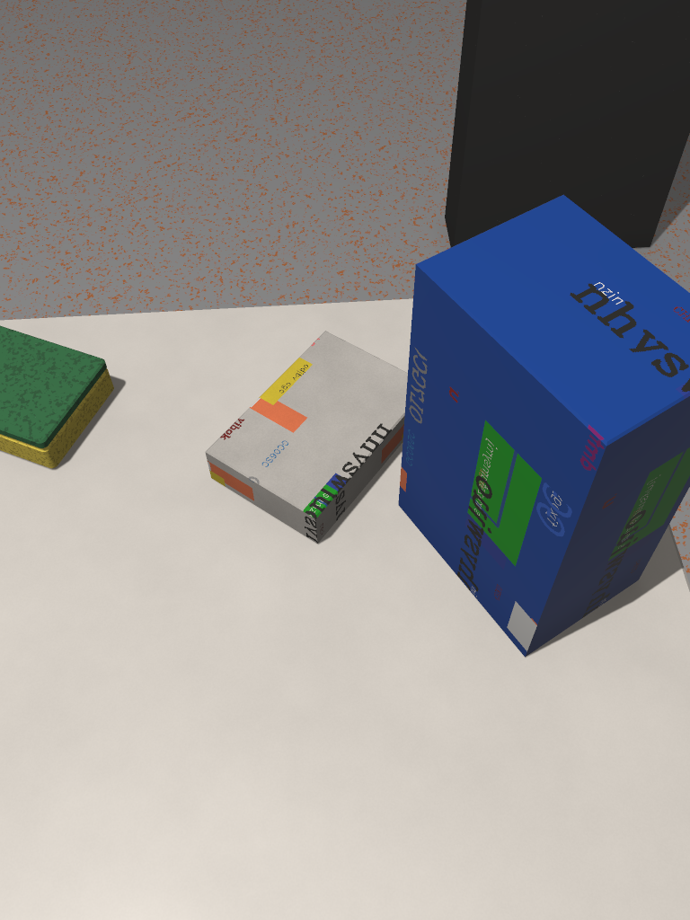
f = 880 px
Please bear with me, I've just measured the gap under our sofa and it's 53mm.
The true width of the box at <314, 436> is 70mm.
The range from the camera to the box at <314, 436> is 429mm.
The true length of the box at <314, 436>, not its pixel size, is 101mm.
